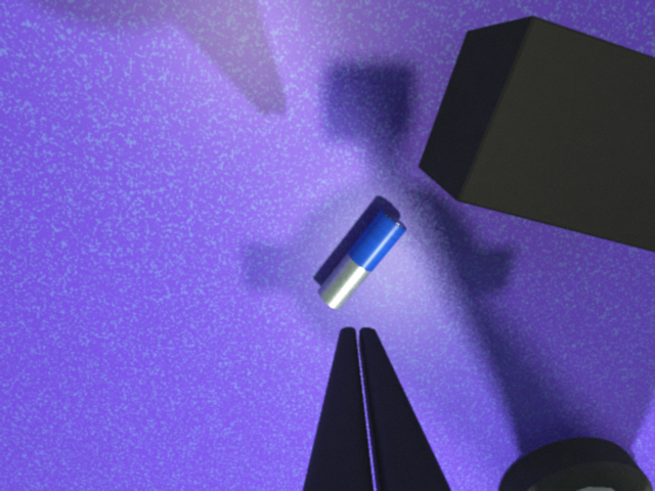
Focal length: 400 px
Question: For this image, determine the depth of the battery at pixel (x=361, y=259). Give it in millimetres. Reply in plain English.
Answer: The distance from the camera to the battery at pixel (x=361, y=259) is 180 mm.

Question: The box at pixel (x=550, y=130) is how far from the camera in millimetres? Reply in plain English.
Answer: The depth of the box at pixel (x=550, y=130) is 123 mm.

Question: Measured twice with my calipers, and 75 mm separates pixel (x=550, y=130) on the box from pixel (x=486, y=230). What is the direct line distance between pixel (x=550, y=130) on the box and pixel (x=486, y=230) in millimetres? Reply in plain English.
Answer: Between pixel (x=550, y=130) on the box and pixel (x=486, y=230), the distance is 75 mm.

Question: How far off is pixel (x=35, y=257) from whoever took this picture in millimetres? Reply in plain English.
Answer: The range from the camera to pixel (x=35, y=257) is 187 mm.

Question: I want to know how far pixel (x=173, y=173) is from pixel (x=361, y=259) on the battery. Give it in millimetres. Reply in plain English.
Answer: From pixel (x=361, y=259) on the battery to pixel (x=173, y=173) it is 90 mm.

